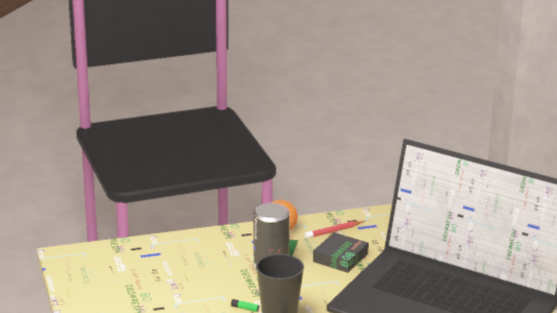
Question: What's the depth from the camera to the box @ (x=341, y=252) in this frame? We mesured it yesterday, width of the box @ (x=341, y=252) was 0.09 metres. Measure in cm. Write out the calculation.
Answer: True span ≈ 9.0 cm (from the question)
Opposite edges: (319, 245), (362, 259)
Apparent span = √((362 - 319)² + (259 - 245)²) = 45 px
Focal length ≈ 1480 px
Depth = focal length × true span / apparent span = 1480 × 9.0 / 45 = 296.0 cm
